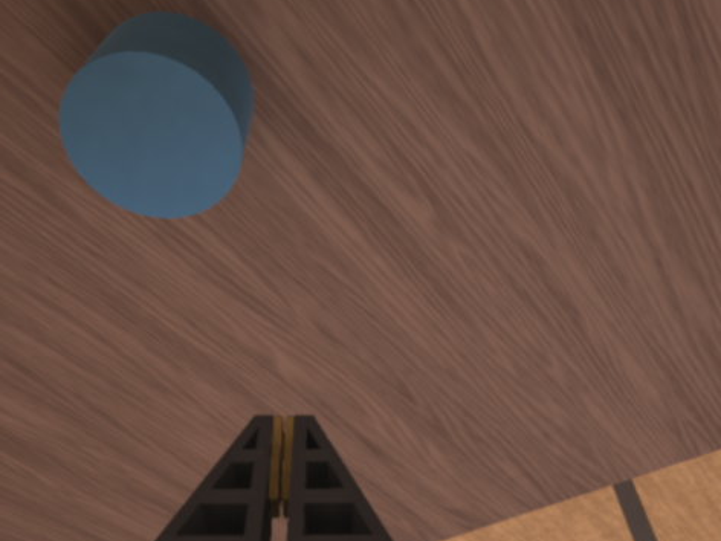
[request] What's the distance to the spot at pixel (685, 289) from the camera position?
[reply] about 27.4cm
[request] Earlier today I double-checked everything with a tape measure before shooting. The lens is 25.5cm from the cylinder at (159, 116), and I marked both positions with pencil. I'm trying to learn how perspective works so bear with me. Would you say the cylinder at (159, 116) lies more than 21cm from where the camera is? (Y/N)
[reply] Y
